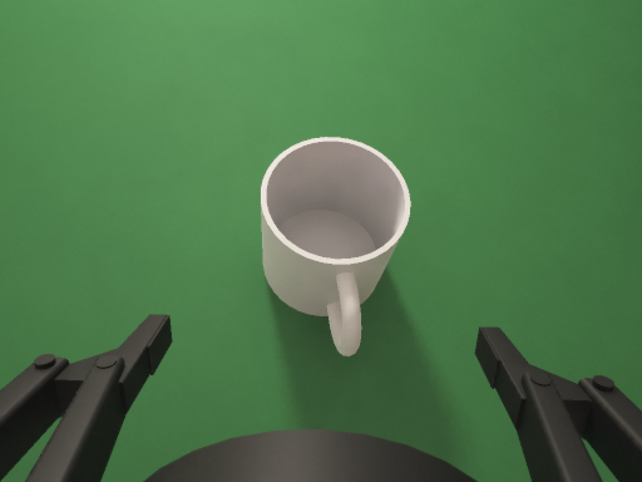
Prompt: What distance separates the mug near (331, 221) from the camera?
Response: 336 millimeters

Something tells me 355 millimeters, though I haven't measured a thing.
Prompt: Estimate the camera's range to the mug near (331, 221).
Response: 336 millimeters

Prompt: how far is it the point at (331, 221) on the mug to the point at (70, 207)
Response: 181 millimeters

